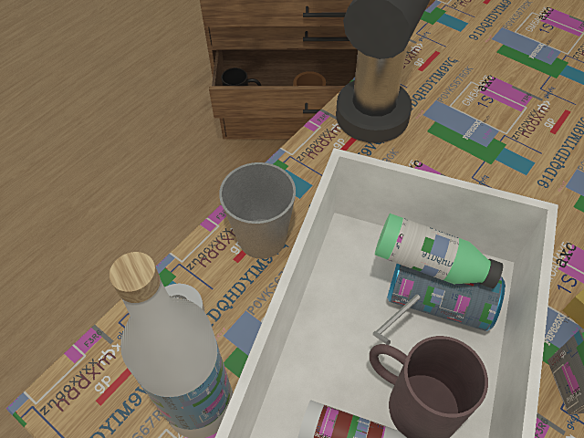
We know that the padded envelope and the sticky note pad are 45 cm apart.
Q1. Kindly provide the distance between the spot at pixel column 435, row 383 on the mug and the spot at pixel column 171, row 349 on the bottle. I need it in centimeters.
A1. 32.9 cm

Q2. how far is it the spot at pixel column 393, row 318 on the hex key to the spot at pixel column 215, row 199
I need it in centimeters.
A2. 121.7 cm

